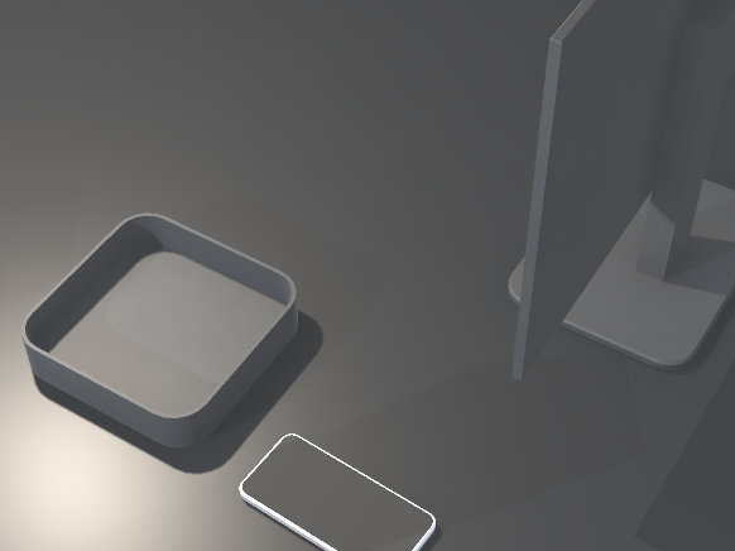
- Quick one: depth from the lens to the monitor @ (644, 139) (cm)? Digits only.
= 108.3
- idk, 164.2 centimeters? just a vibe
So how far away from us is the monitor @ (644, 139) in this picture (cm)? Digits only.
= 108.3
